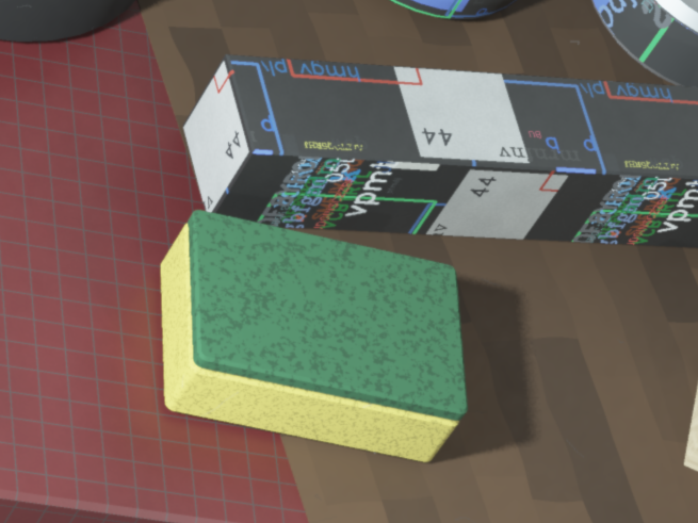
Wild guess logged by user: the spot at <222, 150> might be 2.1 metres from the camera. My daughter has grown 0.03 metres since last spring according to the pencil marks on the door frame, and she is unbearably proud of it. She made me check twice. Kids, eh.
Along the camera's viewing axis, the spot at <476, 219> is 1.46 metres out.
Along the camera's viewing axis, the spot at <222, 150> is 1.42 metres out.
